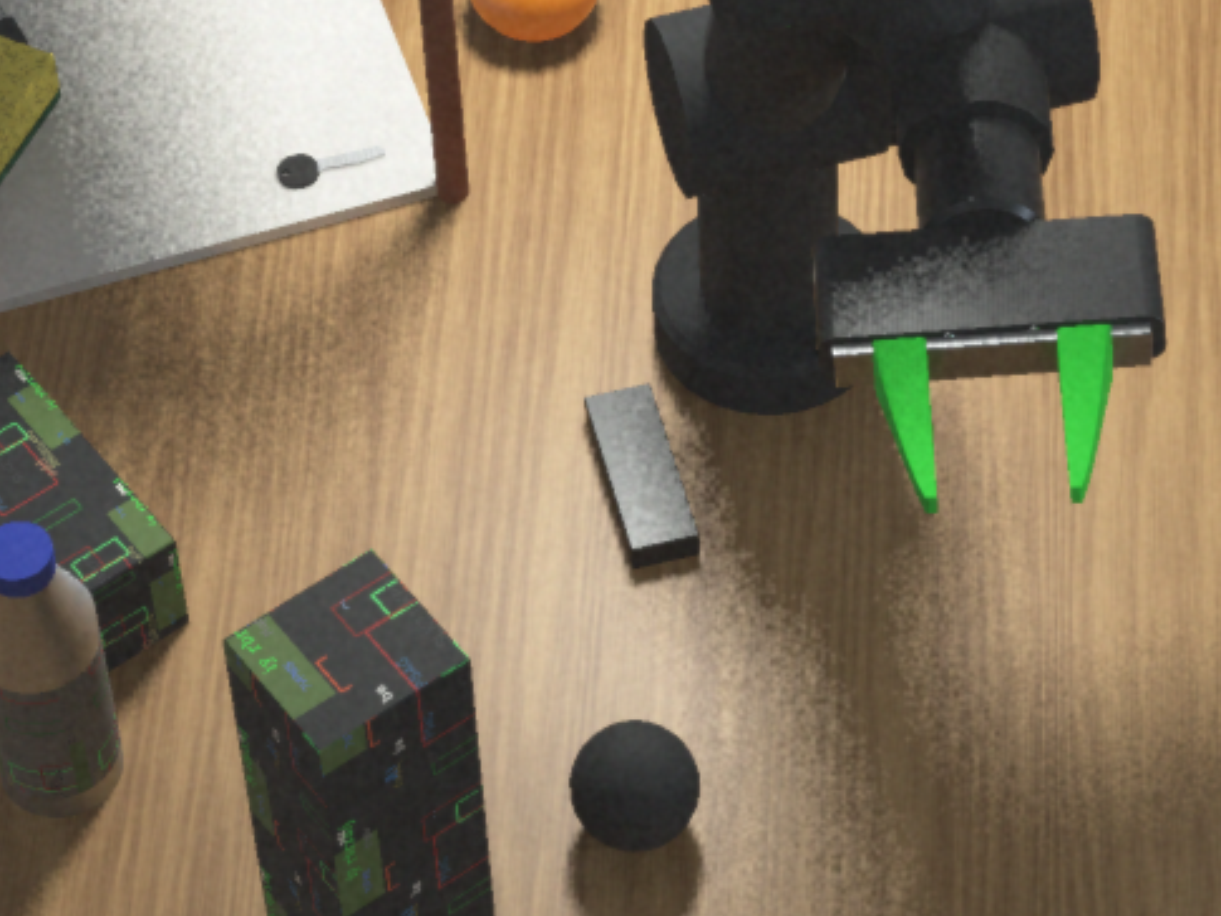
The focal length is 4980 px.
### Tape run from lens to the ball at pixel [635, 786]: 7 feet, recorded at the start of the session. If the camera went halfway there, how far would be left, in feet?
3.5

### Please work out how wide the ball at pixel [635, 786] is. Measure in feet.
0.2

